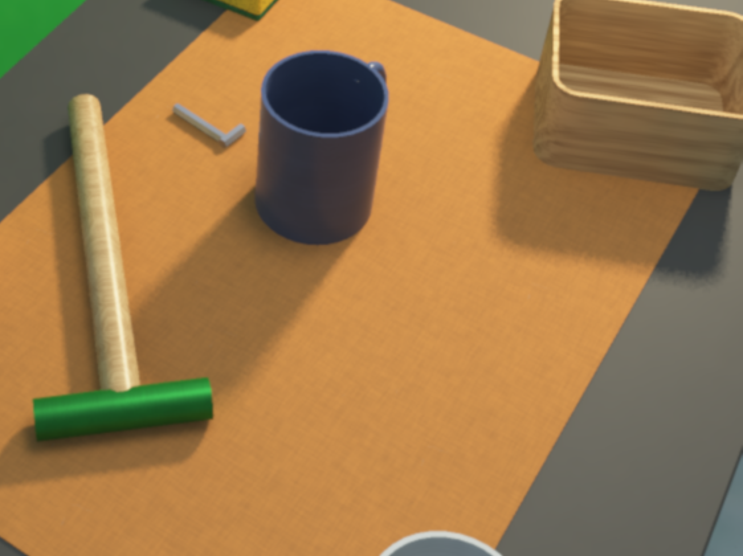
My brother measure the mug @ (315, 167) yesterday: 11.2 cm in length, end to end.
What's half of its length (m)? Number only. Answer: 0.056
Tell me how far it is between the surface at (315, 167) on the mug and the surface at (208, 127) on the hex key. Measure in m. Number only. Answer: 0.122
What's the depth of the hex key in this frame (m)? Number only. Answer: 0.811
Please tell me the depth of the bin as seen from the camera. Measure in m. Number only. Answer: 0.854
